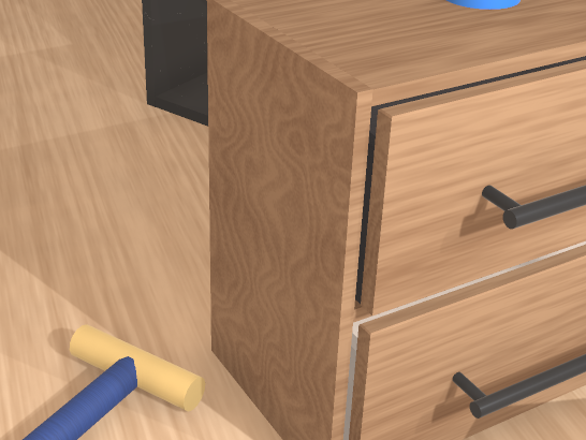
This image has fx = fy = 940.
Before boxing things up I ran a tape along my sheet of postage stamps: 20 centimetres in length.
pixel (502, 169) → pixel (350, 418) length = 19 centimetres
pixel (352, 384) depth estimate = 59 centimetres
